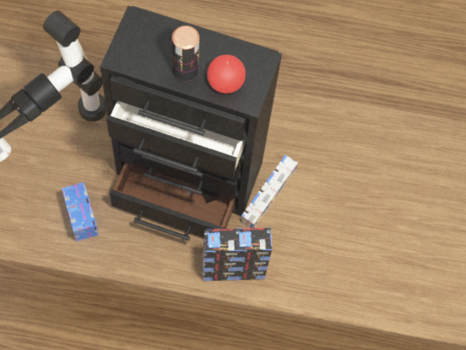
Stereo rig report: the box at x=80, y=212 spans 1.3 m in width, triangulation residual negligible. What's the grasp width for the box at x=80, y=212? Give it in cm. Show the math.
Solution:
1.3 m can't be right, so I'll go by the picture.
Distance ~ 235.7 cm
Opposite edges: (69, 214), (91, 208)
Span in the image = sqrt((91 - 69)**2 + (214 - 208)**2) = 23 px
Focal length ~ 950 px
Physical span = distance * span in the image / focal length = 235.7 * 23 / 950 = 5.7 cm
